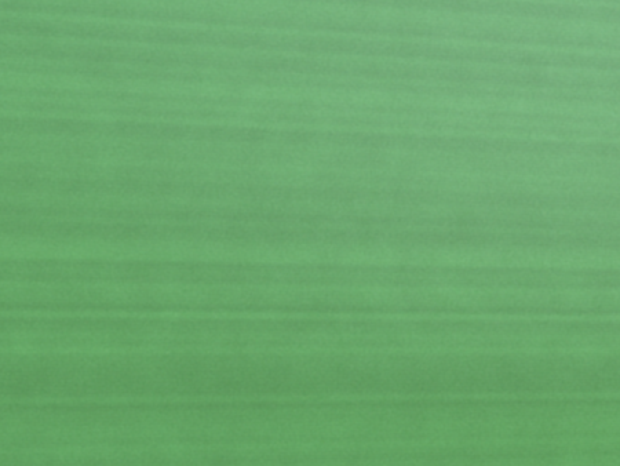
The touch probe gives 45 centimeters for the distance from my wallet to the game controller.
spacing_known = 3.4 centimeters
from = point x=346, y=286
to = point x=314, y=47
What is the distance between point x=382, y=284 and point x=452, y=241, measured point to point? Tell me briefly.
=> Straight line: 1.3 centimeters.
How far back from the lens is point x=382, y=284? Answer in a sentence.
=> The depth is 23.5 centimeters.
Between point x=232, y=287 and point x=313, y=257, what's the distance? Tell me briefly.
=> 1.3 centimeters
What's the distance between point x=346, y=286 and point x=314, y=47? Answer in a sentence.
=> No need to estimate: it's 3.4 centimeters.
